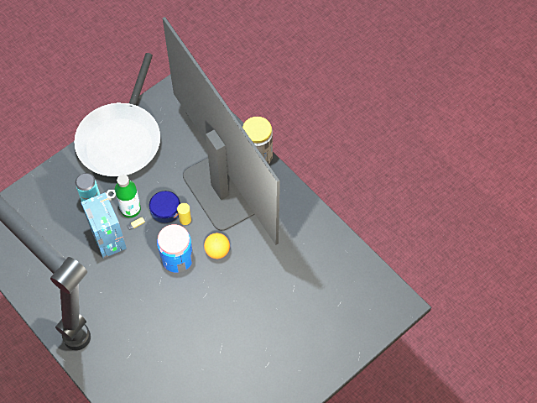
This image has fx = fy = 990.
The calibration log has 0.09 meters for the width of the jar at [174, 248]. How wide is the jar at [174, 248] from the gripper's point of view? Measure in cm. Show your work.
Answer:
True size = 9.0 cm, as given
So the width is 9.0 cm.
